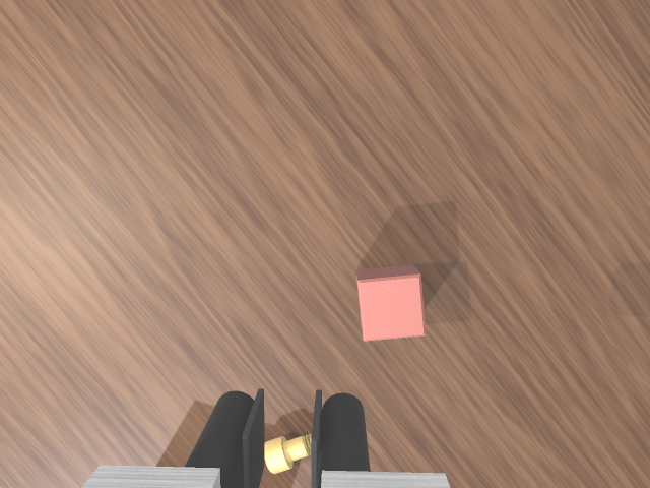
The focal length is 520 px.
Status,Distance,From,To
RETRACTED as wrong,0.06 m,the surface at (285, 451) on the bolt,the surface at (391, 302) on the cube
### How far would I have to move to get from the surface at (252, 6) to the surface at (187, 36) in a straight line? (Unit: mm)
~33 millimetres

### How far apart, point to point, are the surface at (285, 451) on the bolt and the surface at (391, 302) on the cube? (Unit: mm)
~93 millimetres

